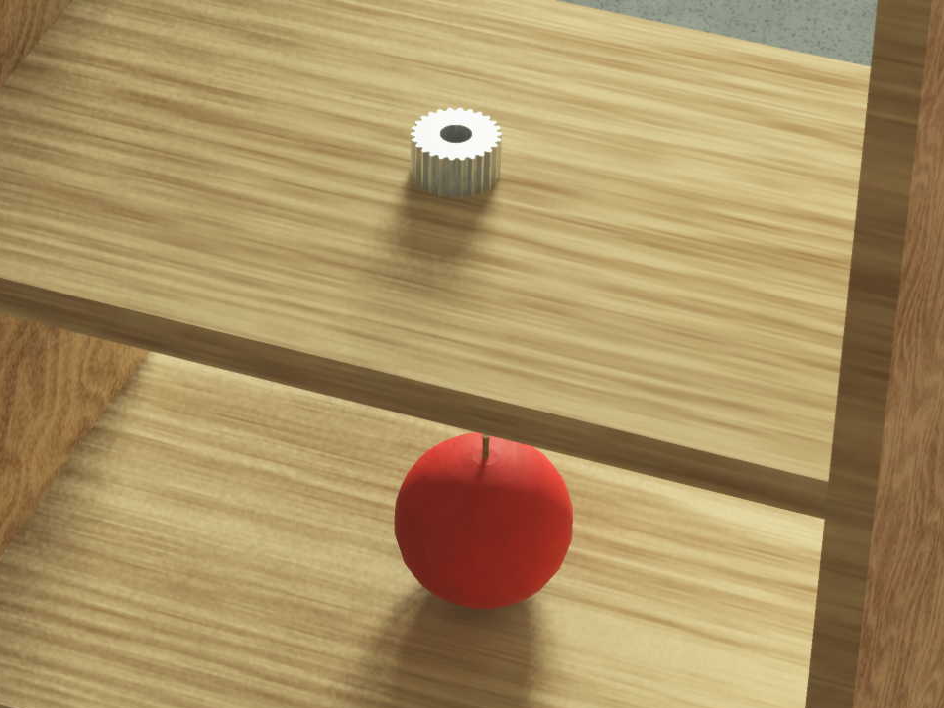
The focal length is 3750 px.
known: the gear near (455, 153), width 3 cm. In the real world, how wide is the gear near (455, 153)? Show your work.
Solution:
Physical size ≈ 3.0 cm (from the question)
So the width is 3.0 cm.
